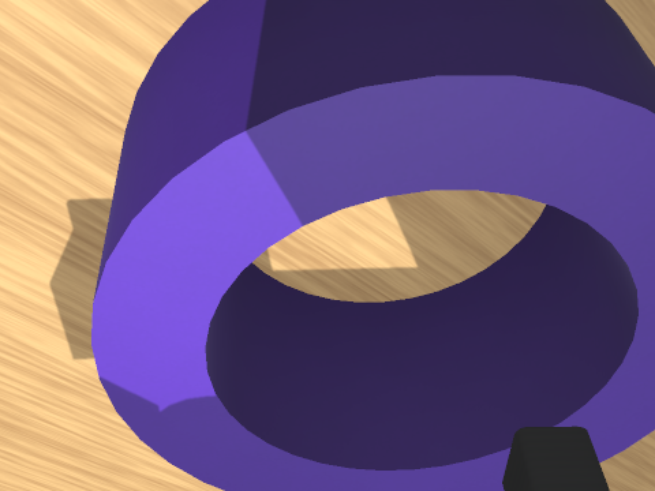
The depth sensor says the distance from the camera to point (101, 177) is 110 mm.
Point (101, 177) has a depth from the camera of 110 mm.
